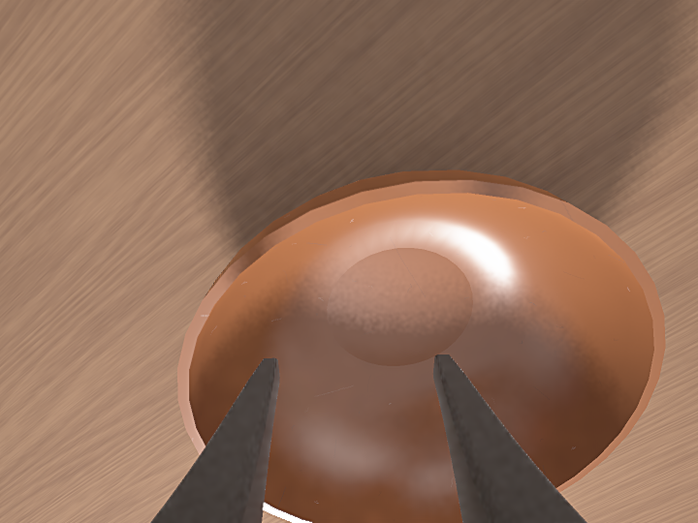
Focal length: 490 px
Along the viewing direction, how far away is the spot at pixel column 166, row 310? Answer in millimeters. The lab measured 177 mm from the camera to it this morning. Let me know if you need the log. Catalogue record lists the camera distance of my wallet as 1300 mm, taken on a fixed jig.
177 mm
